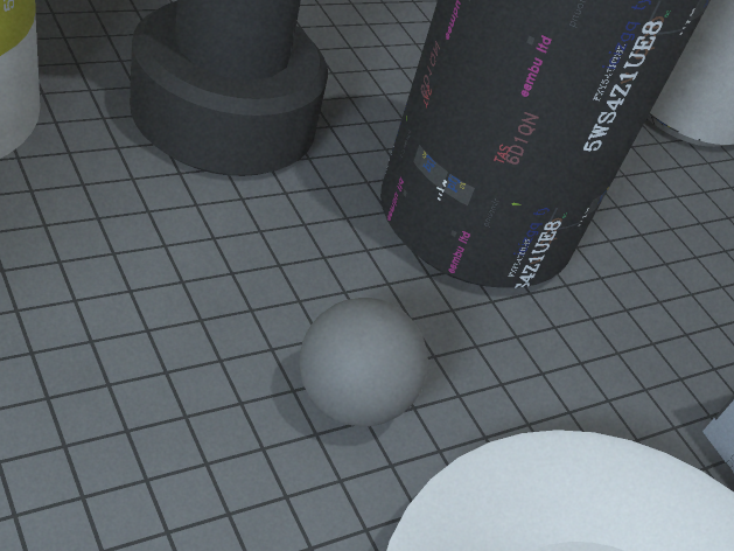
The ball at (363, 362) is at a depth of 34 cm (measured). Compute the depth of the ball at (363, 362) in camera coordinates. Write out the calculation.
Distance = 34.0 cm (given)
Answer: 34.0 cm
